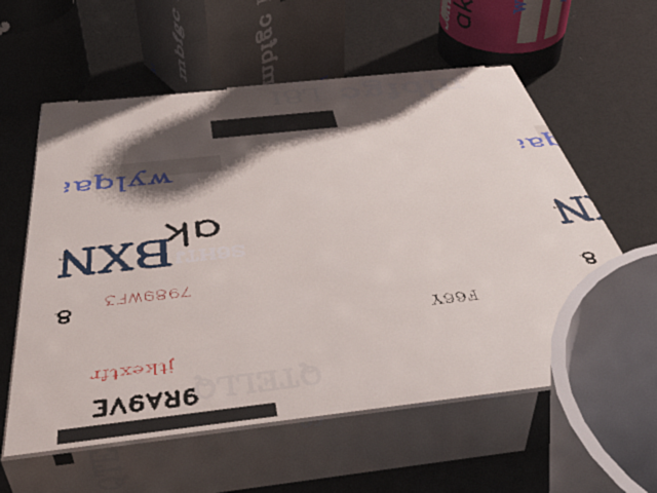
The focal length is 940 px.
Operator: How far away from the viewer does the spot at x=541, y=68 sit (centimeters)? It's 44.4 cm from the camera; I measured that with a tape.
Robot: 44.4 cm, as you mentioned.
